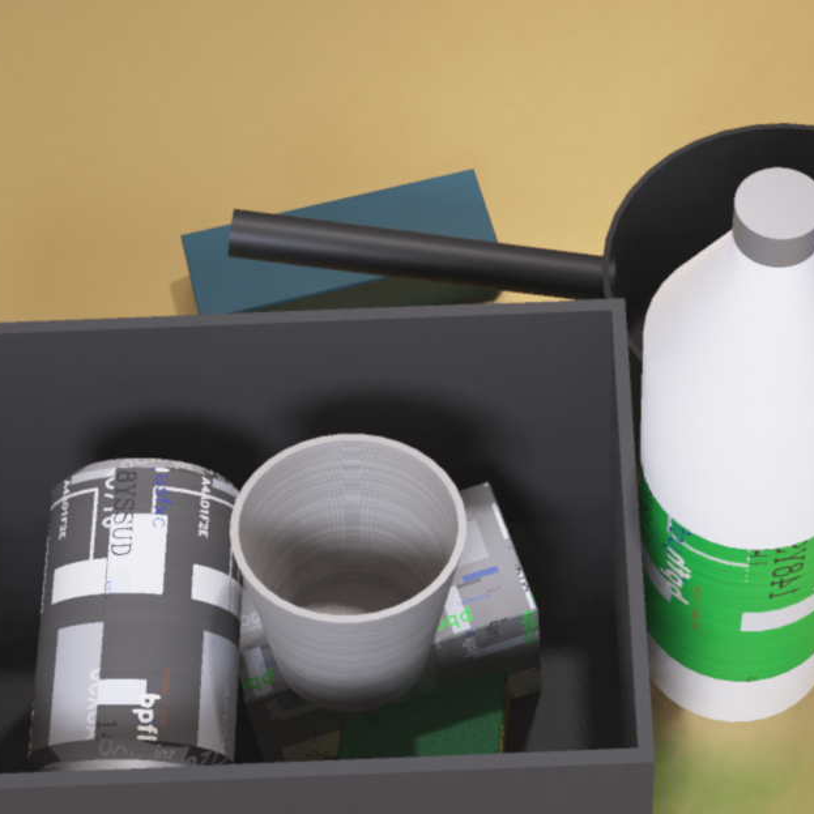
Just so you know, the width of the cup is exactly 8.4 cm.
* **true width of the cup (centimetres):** 8.4
